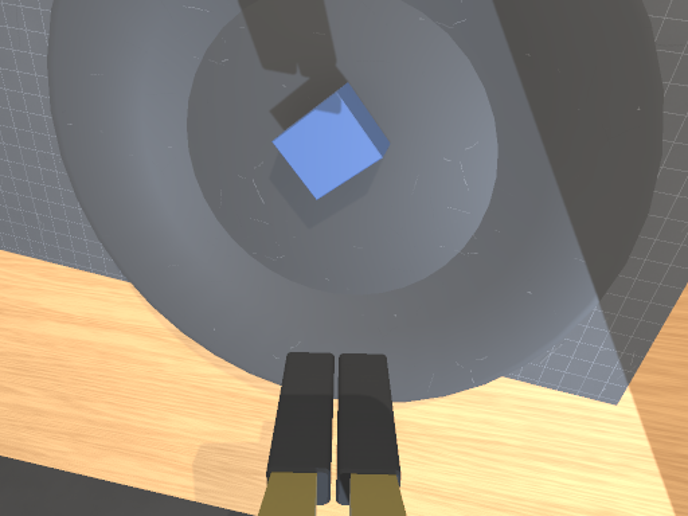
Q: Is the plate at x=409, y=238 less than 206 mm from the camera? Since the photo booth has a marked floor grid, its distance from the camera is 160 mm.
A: Yes.
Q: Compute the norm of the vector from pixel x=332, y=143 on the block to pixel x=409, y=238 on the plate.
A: Around 41 mm.
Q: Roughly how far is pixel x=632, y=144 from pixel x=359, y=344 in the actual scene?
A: Around 104 mm.
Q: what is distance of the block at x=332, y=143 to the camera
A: Around 137 mm.
